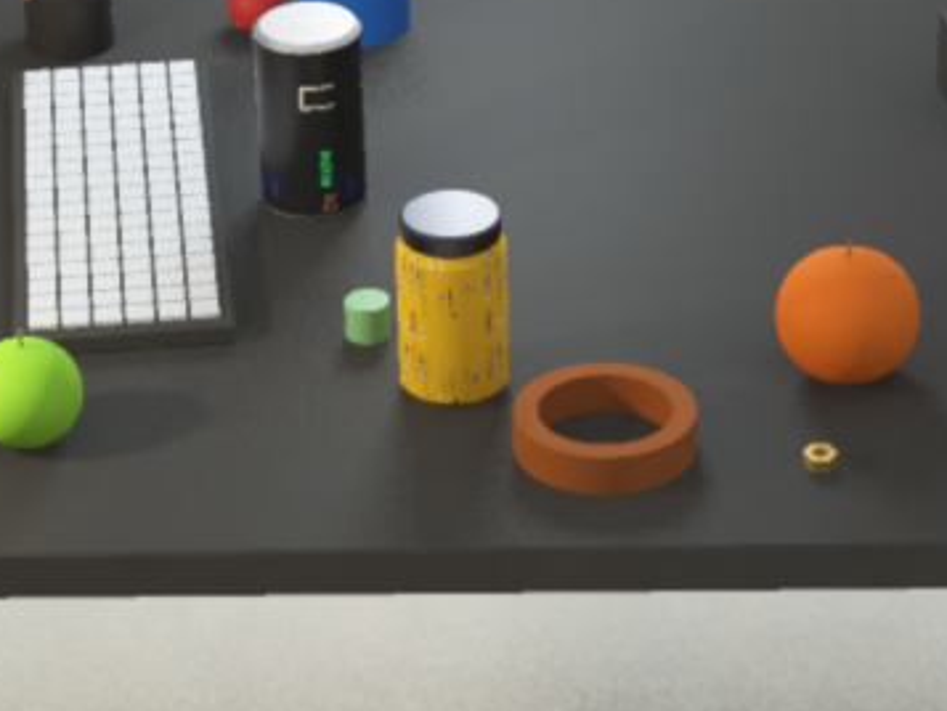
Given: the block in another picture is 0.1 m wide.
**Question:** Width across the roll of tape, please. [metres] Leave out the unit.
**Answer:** 0.1

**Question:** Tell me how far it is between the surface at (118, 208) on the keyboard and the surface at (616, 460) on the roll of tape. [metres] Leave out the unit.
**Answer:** 0.4

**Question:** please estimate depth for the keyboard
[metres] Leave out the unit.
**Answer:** 2.5

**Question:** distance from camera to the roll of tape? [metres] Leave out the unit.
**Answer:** 2.2

